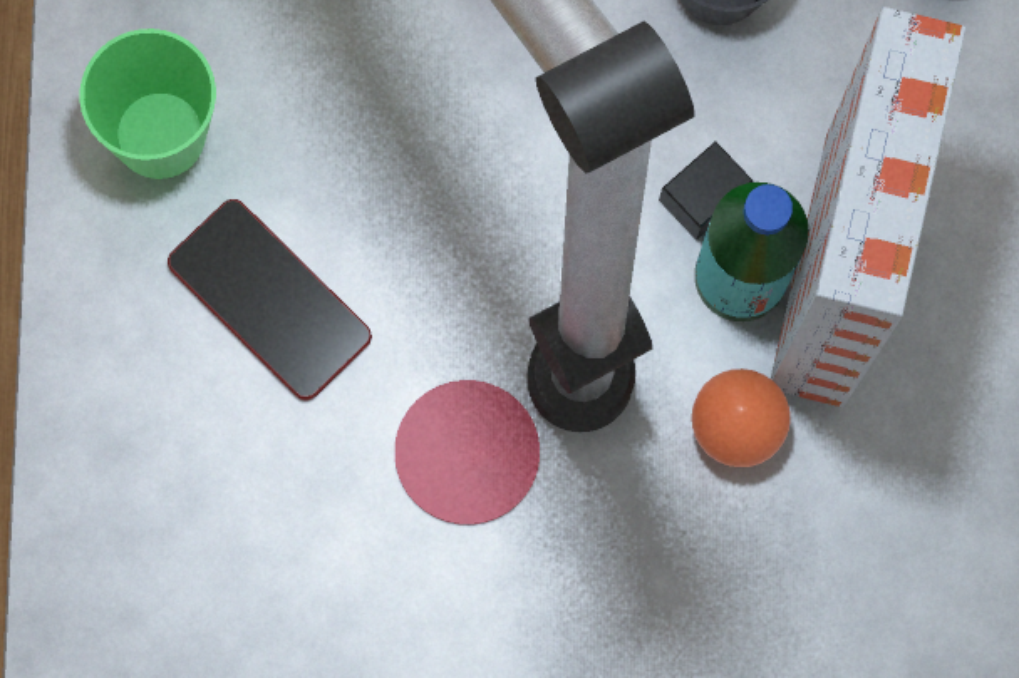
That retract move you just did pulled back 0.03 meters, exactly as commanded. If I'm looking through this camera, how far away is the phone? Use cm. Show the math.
True span: about 14.2 cm
Edges: (198, 228), (341, 371)
Span in the image = sqrt((341 - 198)^2 + (371 - 228)^2) = 202 px
Focal length: about 3350 px
Distance from the camera = focal length * true span / span in the image = 3350 * 14.2 / 202 = 235.5 cm
